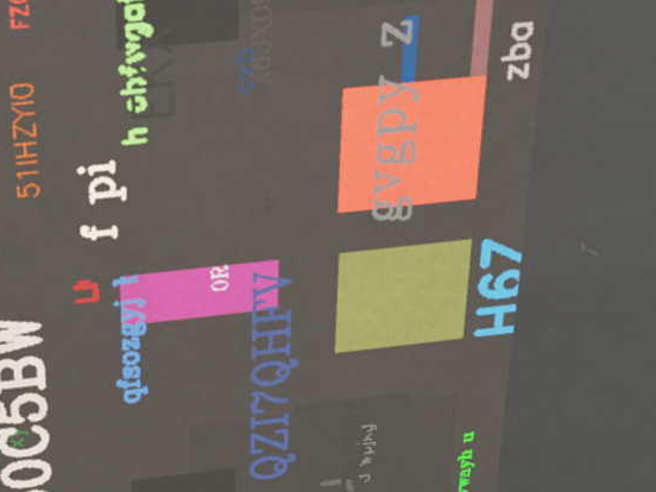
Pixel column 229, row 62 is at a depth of 0.17 metres.
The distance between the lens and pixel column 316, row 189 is 0.18 metres.
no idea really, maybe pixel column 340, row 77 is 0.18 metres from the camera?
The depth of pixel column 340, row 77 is 0.17 metres.
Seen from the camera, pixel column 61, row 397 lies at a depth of 0.19 metres.
